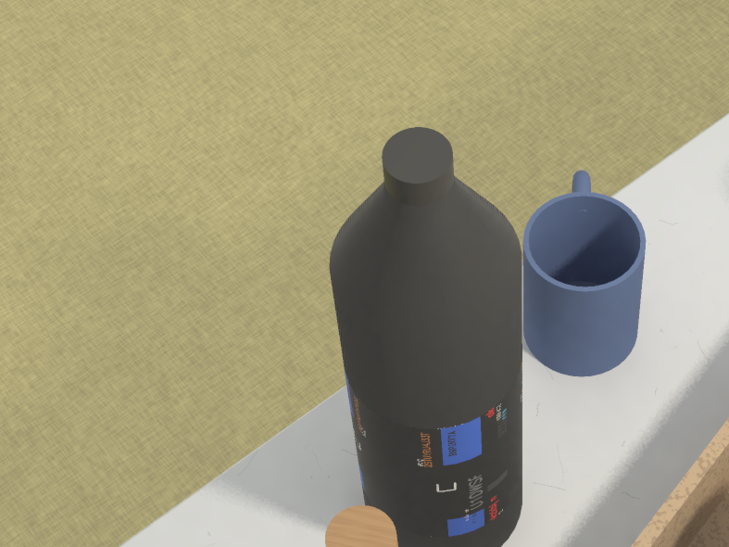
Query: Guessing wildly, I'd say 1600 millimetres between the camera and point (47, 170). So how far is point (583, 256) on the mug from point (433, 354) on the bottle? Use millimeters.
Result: approx 278 millimetres
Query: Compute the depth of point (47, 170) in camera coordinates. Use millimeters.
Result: 1968 millimetres or so.
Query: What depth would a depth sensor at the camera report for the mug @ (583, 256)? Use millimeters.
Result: The mug @ (583, 256) sits about 1096 millimetres away.
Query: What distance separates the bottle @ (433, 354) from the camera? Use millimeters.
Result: 840 millimetres, roughly.
